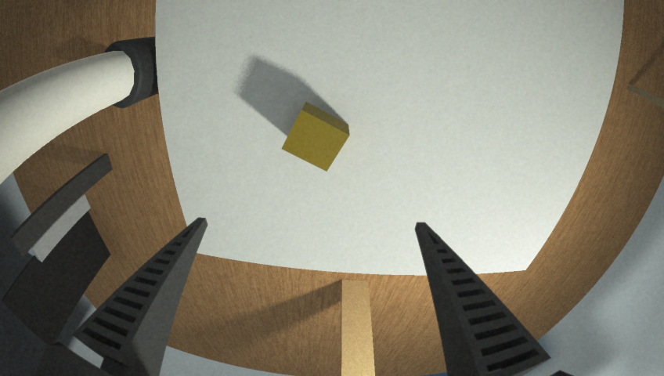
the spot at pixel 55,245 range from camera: 120.2 cm
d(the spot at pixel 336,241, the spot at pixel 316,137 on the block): 17.8 cm
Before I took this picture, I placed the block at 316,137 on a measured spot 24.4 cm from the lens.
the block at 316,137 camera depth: 24.4 cm
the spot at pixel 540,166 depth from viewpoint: 28.6 cm
